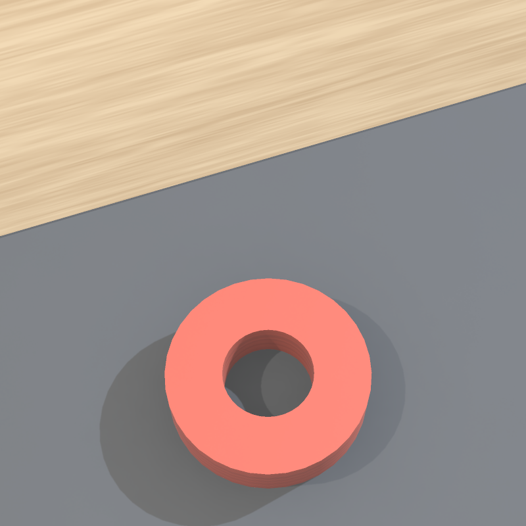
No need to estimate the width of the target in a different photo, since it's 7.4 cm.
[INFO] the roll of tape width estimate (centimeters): 7.1
